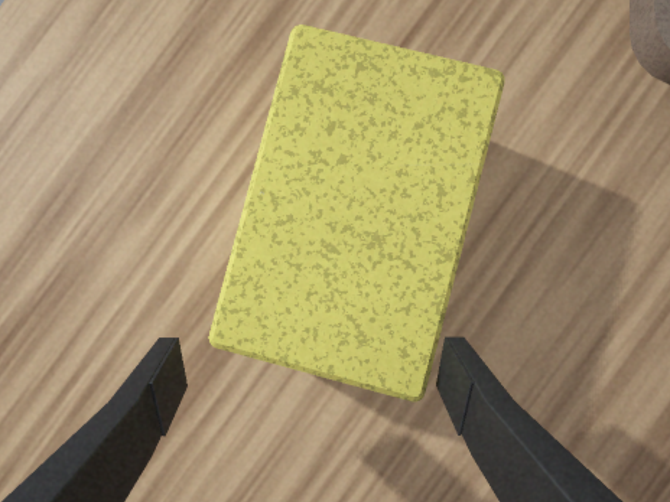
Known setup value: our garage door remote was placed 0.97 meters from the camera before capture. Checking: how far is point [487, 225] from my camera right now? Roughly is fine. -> Approximately 0.16 meters.
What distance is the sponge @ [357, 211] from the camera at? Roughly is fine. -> Close to 0.12 meters.
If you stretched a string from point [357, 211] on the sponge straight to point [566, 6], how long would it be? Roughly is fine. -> Close to 0.14 meters.
